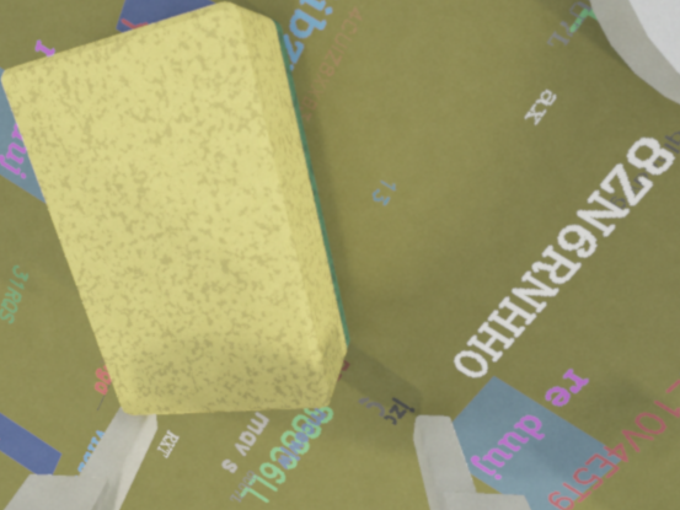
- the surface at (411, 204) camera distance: 0.15m.
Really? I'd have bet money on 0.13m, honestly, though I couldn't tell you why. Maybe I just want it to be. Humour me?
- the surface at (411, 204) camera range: 0.15m.
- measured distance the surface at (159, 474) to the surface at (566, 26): 0.23m.
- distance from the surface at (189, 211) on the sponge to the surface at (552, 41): 0.11m.
